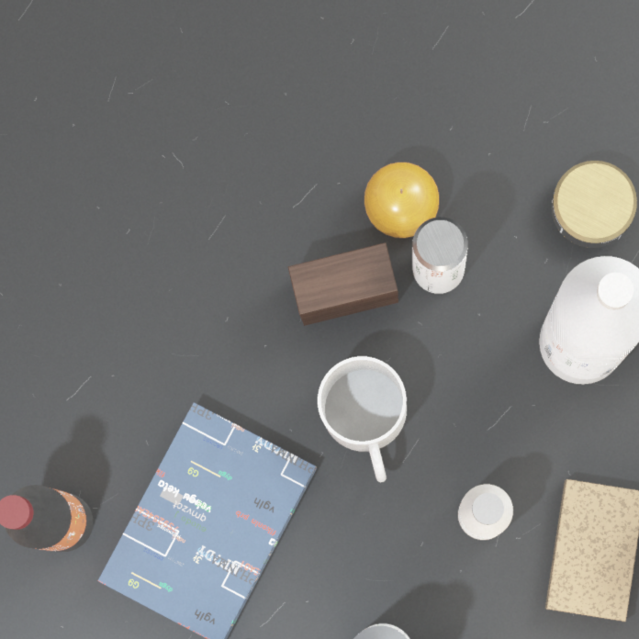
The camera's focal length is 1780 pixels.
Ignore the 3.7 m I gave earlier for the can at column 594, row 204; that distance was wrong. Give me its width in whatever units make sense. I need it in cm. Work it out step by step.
Depth ≈ 180.3 cm
Opposite edges: (556, 185), (631, 223)
Apparent span = √((631 - 556)² + (223 - 185)²) = 84 px
True span = depth · apparent span / focal length = 180.3 · 84 / 1780 = 8.5 cm
